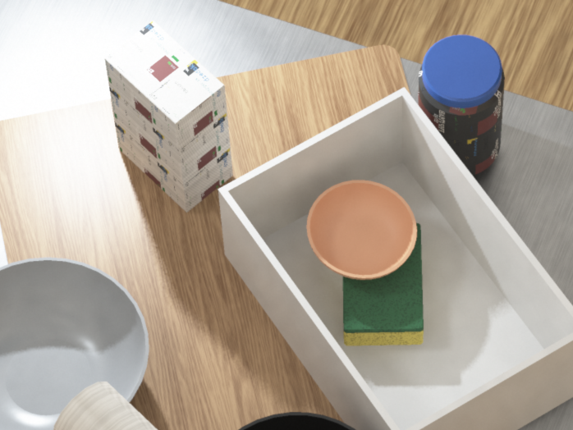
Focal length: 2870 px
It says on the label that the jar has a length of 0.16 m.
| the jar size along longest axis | 0.16 m |
